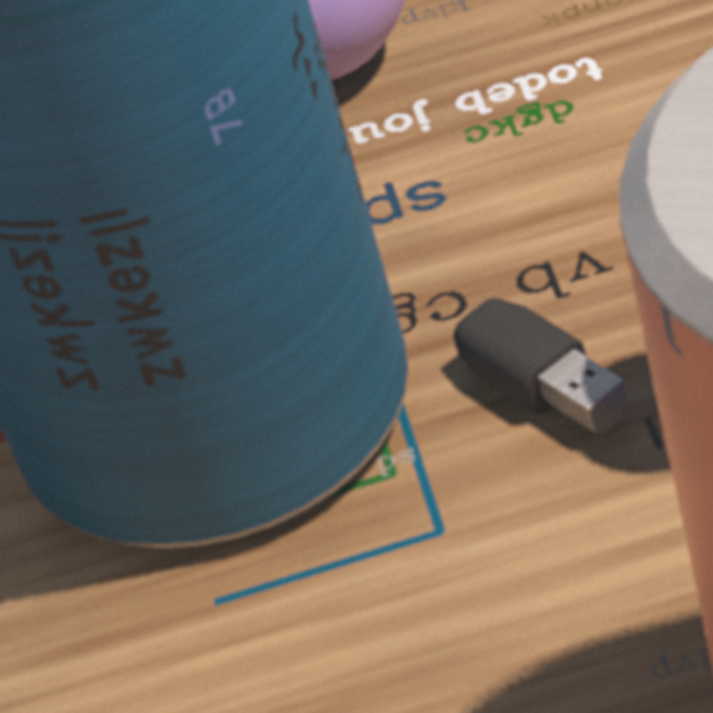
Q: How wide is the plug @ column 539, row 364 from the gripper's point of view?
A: 1.4 centimetres
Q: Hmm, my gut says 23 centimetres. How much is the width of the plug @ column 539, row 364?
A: 1.4 centimetres
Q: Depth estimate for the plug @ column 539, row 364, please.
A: 48.2 centimetres
